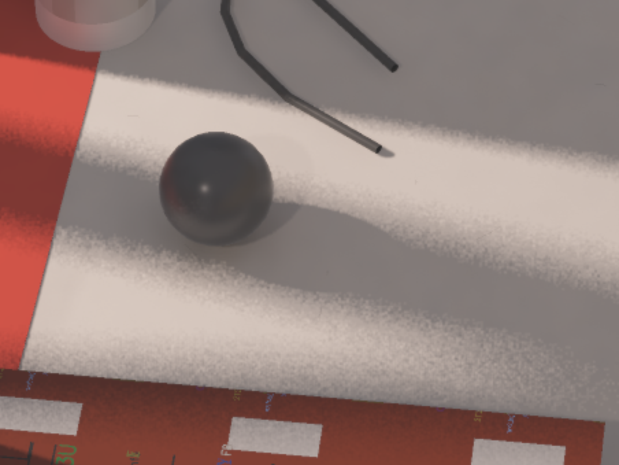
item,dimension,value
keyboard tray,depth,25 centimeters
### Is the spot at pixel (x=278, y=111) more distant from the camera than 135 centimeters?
yes

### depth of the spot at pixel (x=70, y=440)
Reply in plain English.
Roughly 174 centimeters from the viewpoint.

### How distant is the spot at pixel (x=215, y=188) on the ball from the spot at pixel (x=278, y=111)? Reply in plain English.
I get 9 centimeters.

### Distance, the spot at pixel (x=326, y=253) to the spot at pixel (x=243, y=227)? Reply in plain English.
It's about 4 centimeters.

